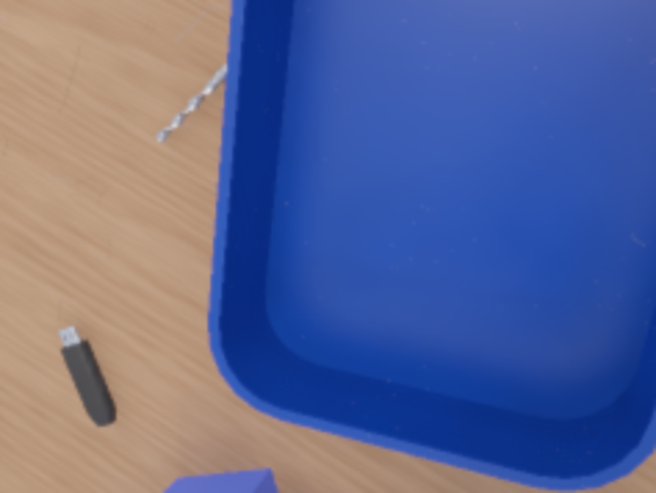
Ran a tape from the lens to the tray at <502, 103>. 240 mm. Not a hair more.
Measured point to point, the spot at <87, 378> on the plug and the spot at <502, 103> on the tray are 191 mm apart.
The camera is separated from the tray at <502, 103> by 240 mm.
